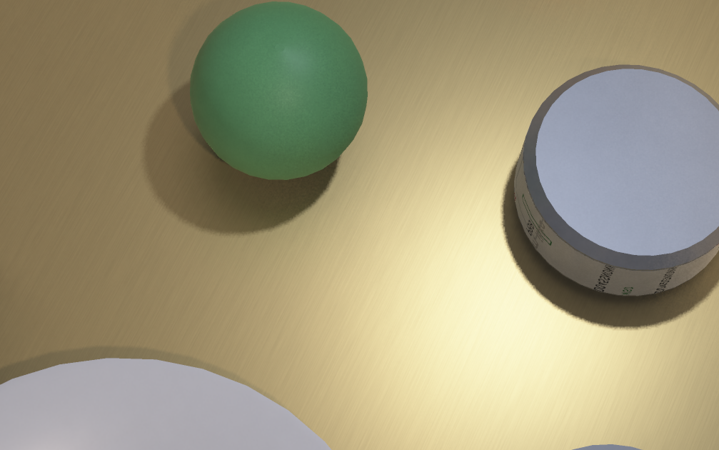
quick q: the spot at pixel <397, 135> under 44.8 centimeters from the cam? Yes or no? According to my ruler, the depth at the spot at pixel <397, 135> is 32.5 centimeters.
Yes
